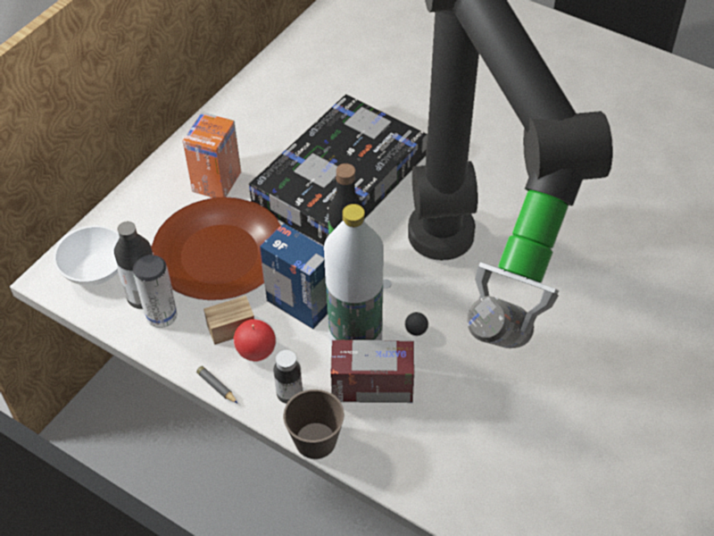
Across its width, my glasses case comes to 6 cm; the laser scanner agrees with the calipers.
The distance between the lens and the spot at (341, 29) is 230 cm.
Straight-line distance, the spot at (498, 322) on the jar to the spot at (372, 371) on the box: 31 cm.
